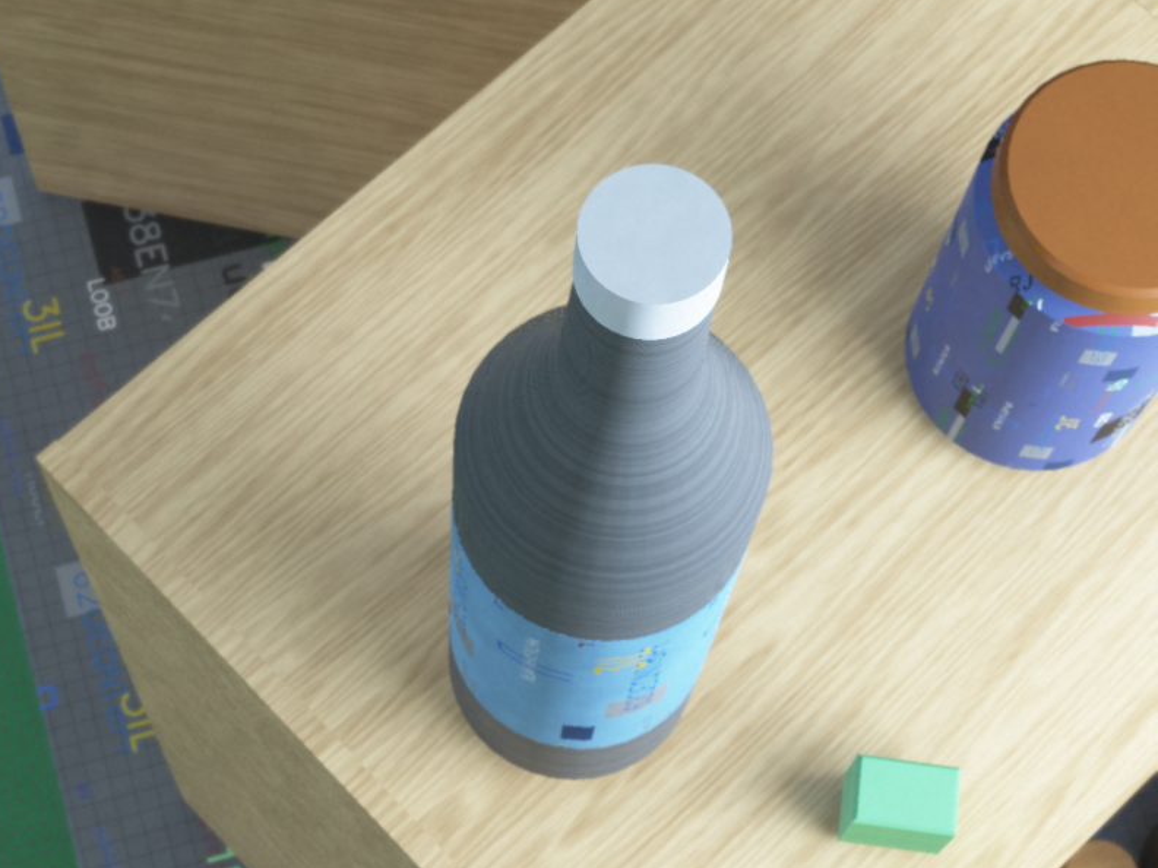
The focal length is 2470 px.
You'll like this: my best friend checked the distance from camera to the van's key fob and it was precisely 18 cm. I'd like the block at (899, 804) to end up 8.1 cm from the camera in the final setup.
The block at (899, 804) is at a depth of 71.8 cm.
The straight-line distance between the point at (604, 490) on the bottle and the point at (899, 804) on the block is 21.5 cm.
